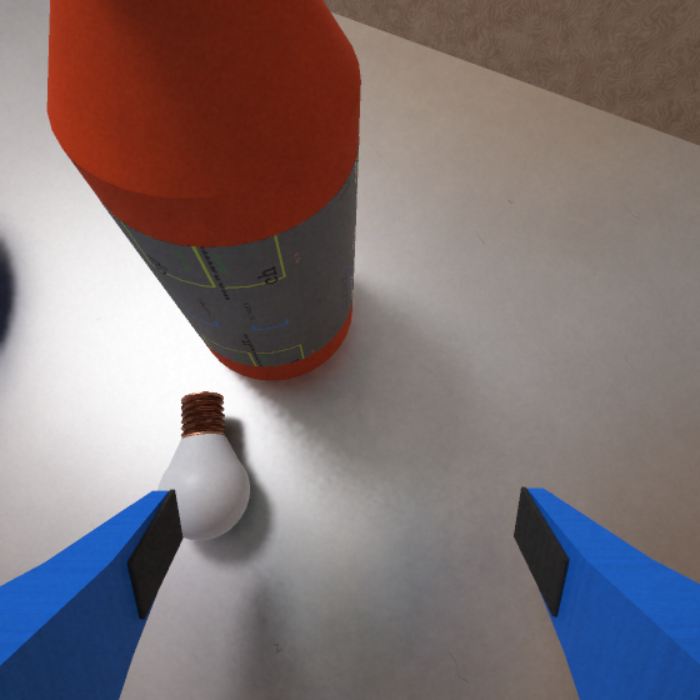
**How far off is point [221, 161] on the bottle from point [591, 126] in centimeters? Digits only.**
21.6

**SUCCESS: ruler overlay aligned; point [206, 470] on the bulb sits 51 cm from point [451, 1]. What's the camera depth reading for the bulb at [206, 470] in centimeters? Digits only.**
12.4

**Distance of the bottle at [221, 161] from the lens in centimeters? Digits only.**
7.1

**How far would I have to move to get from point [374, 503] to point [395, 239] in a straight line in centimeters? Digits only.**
10.7

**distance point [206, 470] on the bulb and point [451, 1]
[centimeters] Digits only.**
51

